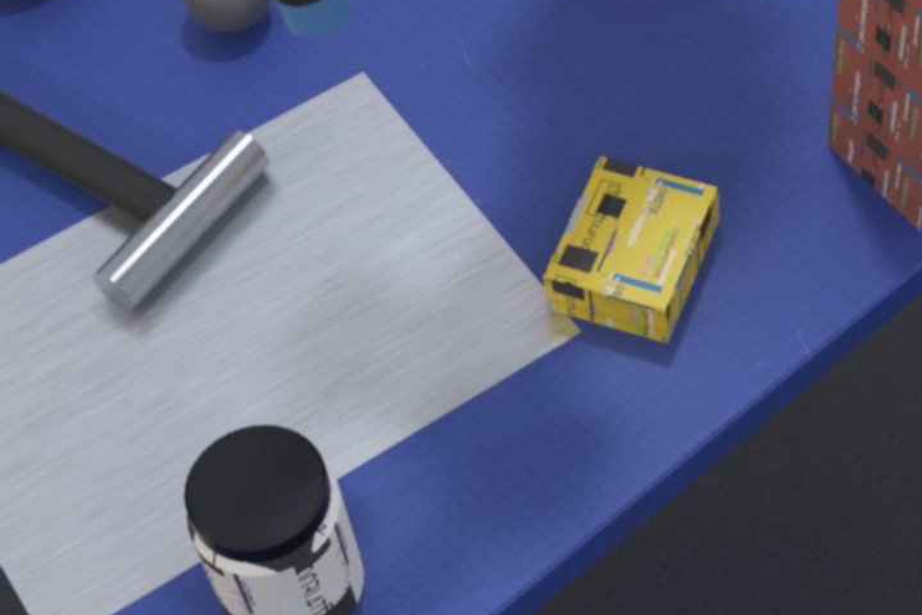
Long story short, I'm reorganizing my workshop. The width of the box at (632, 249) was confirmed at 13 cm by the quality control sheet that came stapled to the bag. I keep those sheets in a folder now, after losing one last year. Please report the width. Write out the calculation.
Real size ≈ 13.0 cm (as stated)
Answer: 13.0 cm
